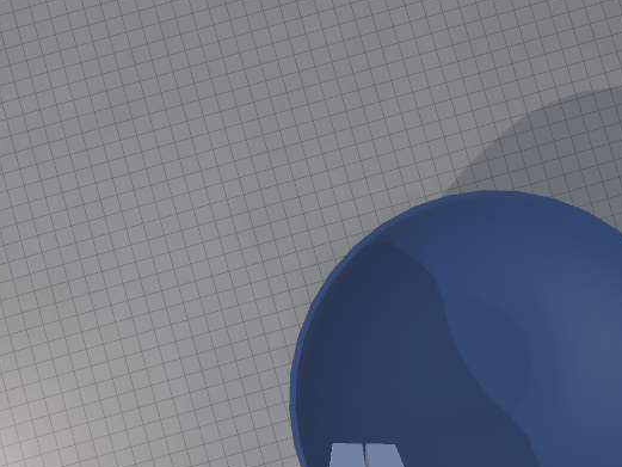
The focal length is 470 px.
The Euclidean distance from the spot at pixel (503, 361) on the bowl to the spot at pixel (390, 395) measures 6.9cm.
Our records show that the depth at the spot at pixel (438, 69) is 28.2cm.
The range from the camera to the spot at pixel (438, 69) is 28.2cm.
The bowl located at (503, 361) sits 27.4cm from the camera.
